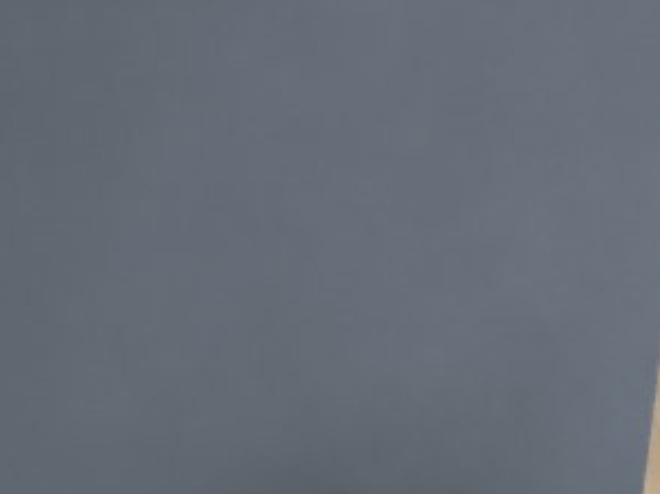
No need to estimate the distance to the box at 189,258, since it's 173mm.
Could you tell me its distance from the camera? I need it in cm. 17.3
